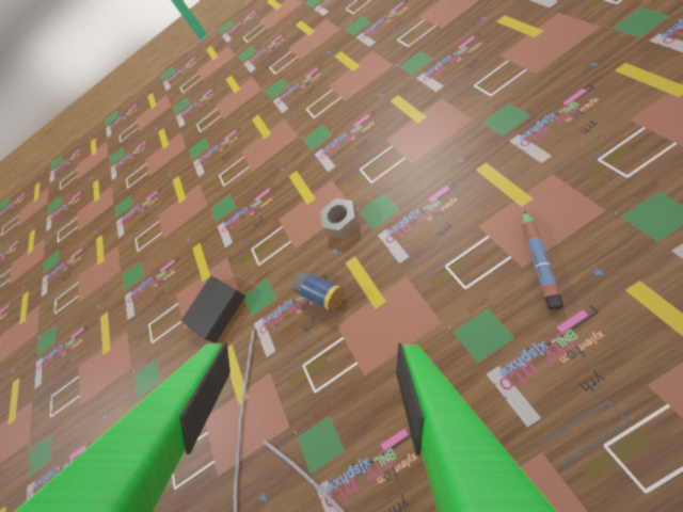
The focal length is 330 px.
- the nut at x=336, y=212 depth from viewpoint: 0.389 m
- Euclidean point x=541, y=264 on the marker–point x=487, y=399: 0.119 m
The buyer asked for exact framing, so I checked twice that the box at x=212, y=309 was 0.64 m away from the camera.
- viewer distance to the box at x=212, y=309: 0.64 m
